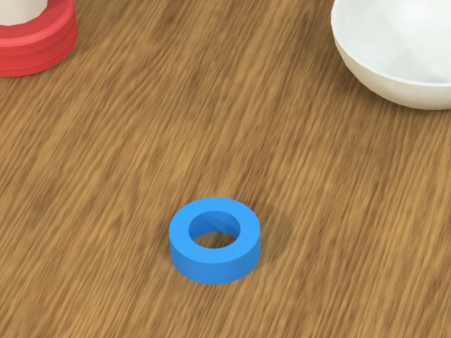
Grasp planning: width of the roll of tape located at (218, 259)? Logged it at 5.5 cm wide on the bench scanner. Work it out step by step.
True size = 5.5 cm (your figure)
There's nothing to calculate: the width is 5.5 cm.
